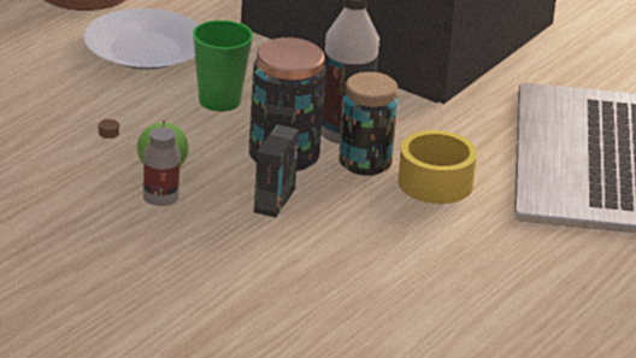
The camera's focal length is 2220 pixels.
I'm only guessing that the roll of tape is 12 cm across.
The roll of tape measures 9 cm across.
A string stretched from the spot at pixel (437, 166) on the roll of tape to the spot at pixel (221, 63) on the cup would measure 32 cm.
